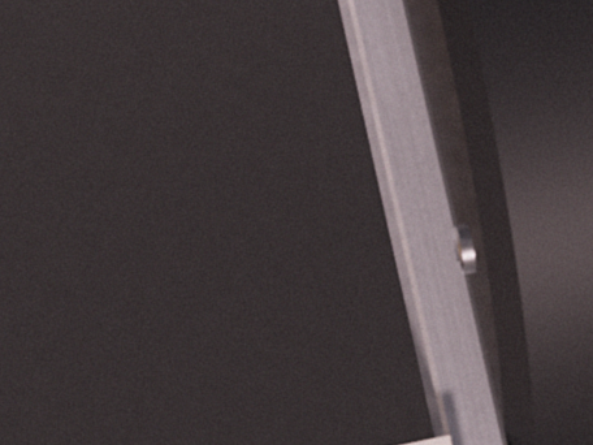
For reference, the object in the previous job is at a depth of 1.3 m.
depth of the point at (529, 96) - 0.63 m
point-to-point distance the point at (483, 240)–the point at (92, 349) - 0.24 m
